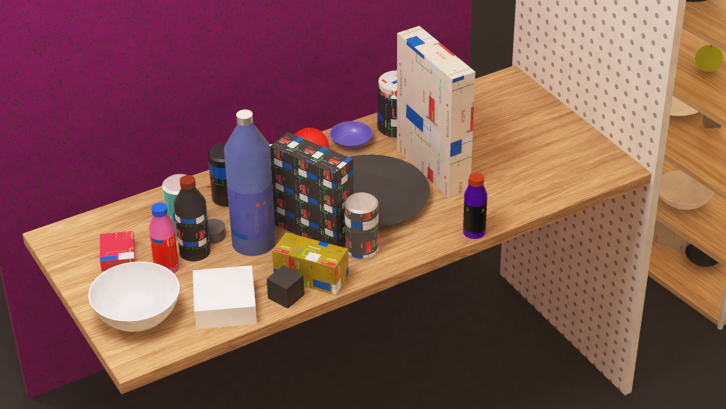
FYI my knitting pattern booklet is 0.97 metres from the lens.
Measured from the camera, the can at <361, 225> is 2.9 metres away.
